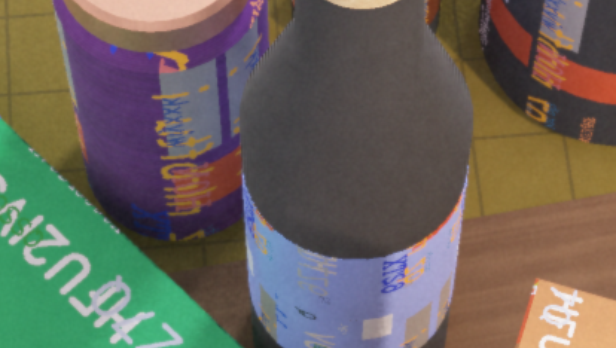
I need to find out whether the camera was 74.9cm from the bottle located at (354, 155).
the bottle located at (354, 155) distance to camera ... 55.3cm
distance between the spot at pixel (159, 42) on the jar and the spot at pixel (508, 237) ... 16cm
